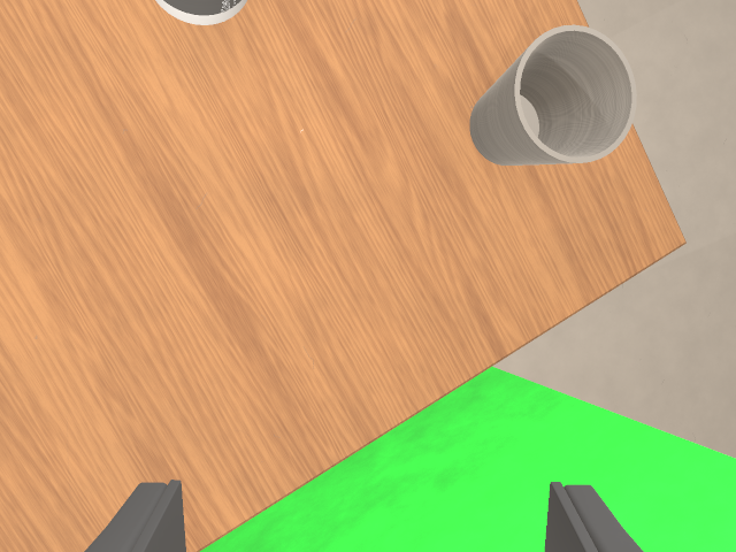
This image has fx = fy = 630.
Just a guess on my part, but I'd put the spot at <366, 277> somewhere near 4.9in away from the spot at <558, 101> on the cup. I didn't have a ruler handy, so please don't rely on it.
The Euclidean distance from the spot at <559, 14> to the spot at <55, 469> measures 16.4in.
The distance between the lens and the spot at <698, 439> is 51.3in.
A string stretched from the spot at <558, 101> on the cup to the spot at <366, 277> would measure 6.3in.
